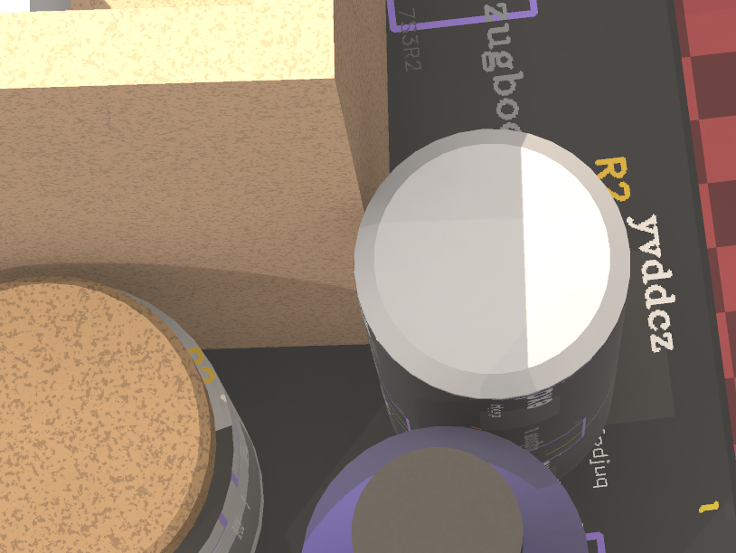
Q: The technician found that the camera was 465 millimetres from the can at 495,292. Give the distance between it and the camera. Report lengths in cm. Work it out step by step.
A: Distance from the camera = 46.5 cm (your figure)
No estimate is needed, so the answer is 46.5 cm.
